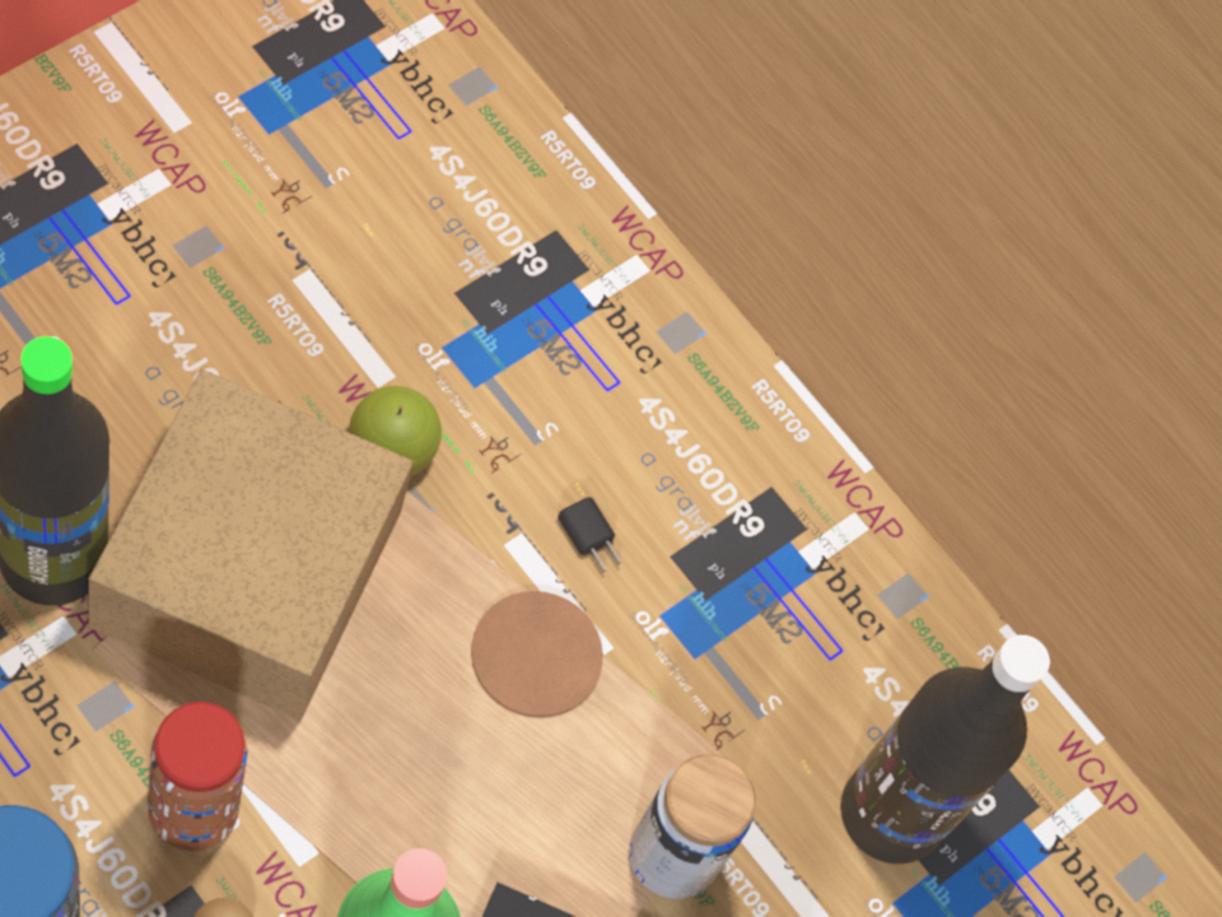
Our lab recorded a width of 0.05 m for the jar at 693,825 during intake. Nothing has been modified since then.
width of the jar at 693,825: 0.05 m
